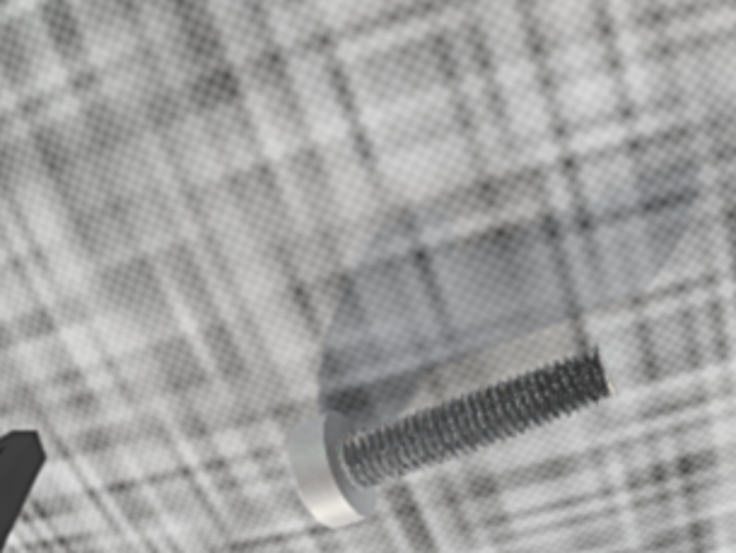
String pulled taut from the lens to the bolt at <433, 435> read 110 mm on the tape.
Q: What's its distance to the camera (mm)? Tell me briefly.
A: Based on your figure, 110 mm.
